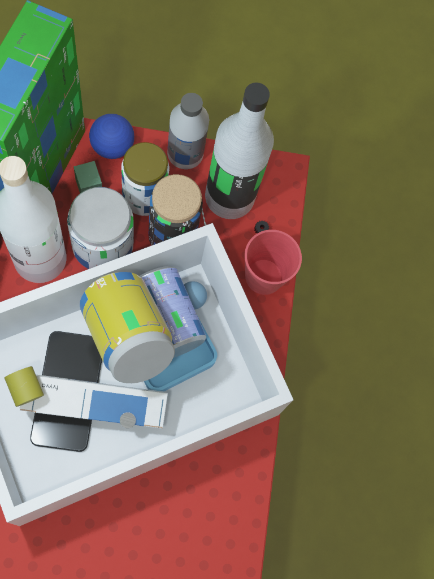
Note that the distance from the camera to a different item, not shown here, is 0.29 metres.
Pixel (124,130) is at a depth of 1.258 metres.
